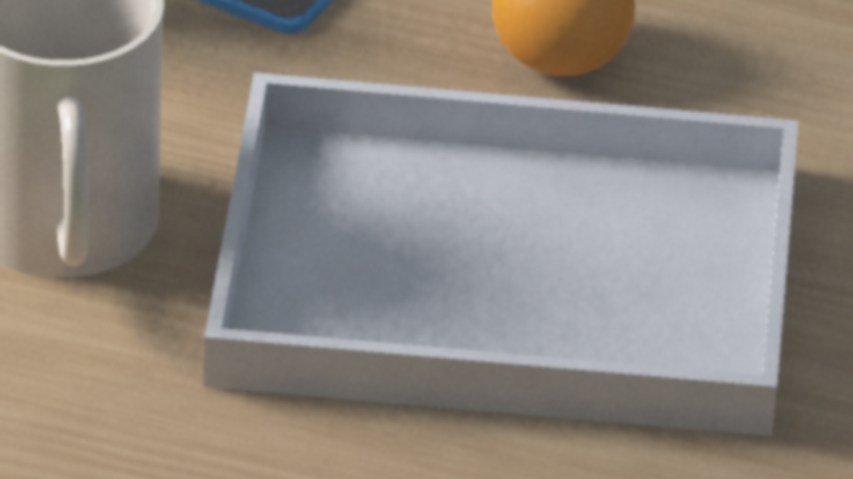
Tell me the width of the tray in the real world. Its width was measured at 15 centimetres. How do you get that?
True size = 15.0 cm (given)
So the width is 15.0 cm.
